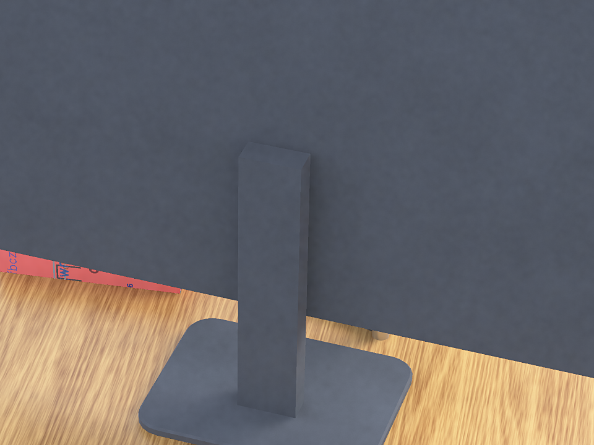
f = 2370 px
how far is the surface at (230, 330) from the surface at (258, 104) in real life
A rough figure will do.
0.3 metres
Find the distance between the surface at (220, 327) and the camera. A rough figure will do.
2.2 metres
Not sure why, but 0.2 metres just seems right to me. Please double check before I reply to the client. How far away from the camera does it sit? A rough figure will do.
2.2 metres
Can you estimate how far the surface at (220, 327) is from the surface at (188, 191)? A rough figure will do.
0.2 metres
